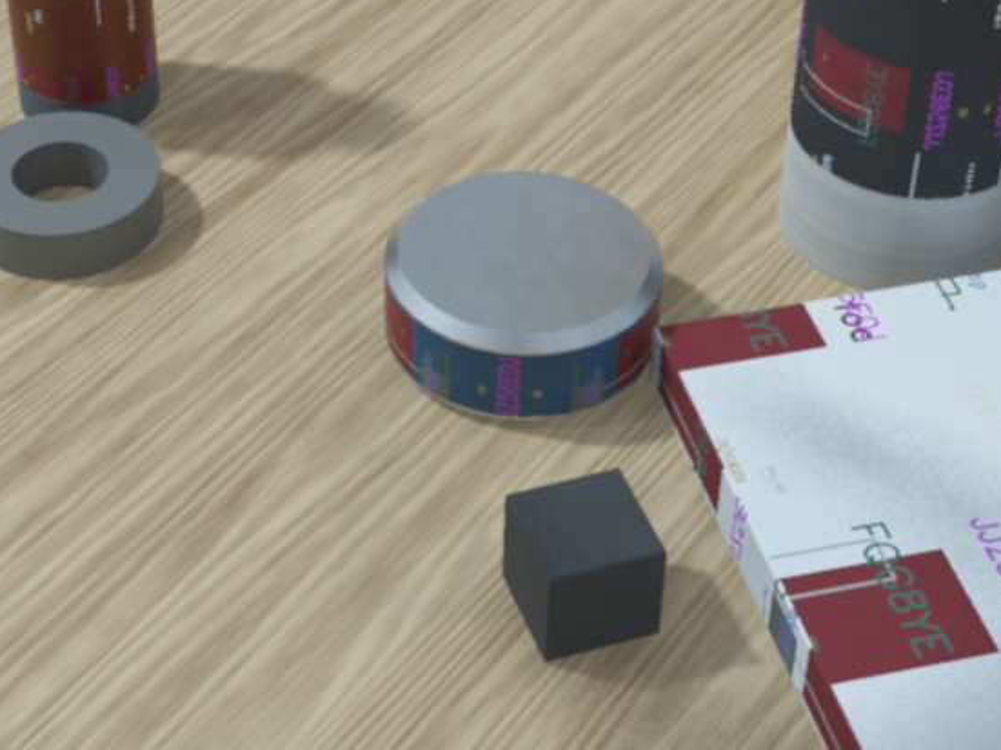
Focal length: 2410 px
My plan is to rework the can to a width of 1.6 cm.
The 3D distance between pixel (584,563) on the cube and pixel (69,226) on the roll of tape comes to 22.1 cm.
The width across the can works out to 8.2 cm.
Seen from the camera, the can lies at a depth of 71.6 cm.
